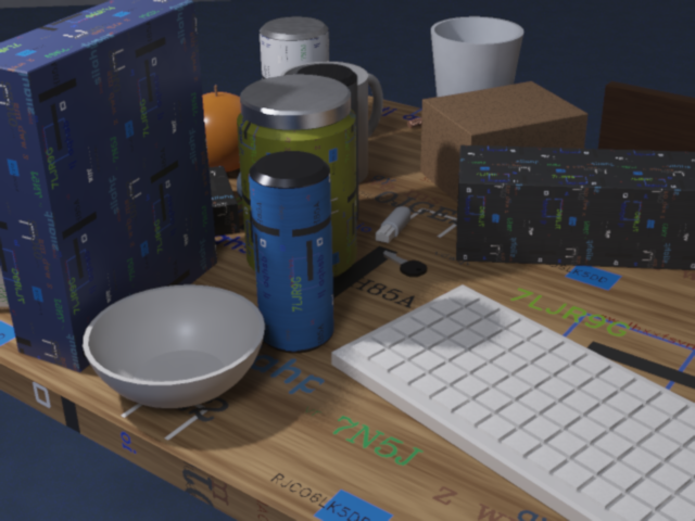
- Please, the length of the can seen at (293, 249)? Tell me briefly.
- Around 139 millimetres long.
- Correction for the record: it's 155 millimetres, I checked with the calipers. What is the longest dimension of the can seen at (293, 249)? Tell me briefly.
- 155 millimetres end to end.
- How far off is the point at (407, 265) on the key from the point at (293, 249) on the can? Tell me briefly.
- 185 millimetres
